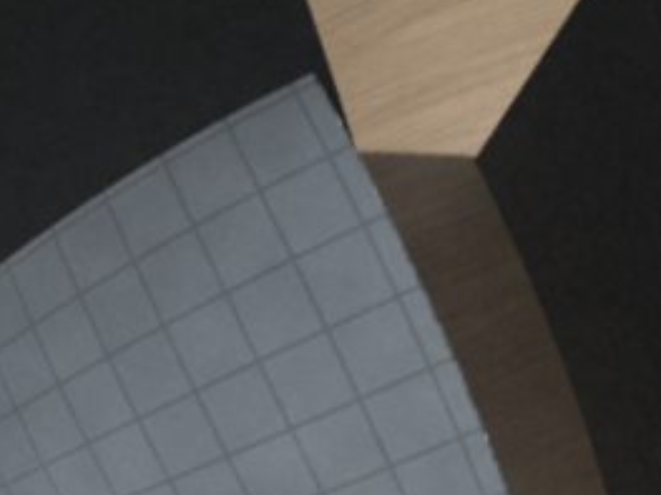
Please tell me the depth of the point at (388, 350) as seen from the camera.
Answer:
31.3 centimetres
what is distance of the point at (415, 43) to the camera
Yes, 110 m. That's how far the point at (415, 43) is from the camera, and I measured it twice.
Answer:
Roughly 111.8 centimetres. The 110 m figure must have the wrong number or unit.
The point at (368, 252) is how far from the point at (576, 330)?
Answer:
68.4 centimetres
